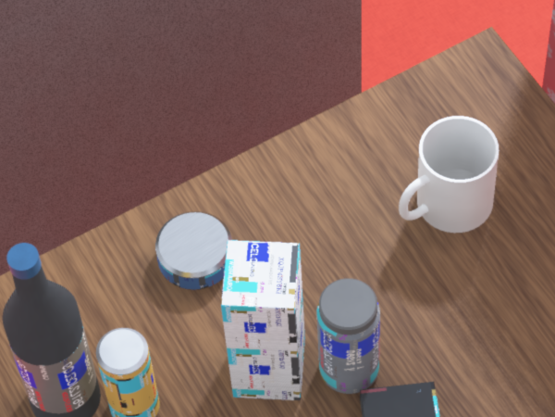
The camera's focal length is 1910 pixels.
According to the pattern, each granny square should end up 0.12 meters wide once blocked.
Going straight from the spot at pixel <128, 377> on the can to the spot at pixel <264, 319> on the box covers 0.15 meters.
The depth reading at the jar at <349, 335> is 1.92 meters.
